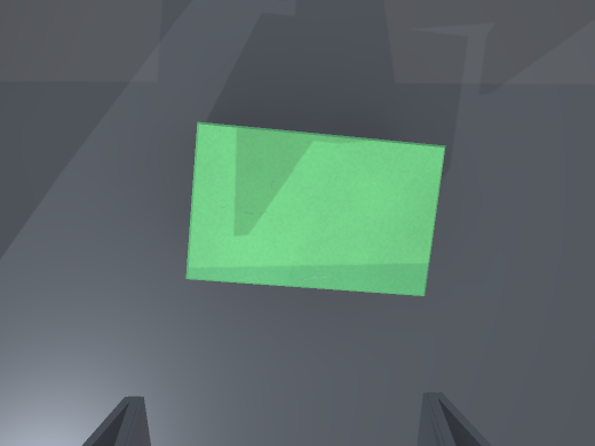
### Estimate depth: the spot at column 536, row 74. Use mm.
Approximately 178 millimetres

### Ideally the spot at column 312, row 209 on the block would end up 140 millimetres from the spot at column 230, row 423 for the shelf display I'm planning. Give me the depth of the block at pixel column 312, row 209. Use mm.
Approximately 140 millimetres

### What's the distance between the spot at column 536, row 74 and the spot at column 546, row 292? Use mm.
Approximately 72 millimetres

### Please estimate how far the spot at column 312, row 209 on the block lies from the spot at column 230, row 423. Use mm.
Approximately 89 millimetres

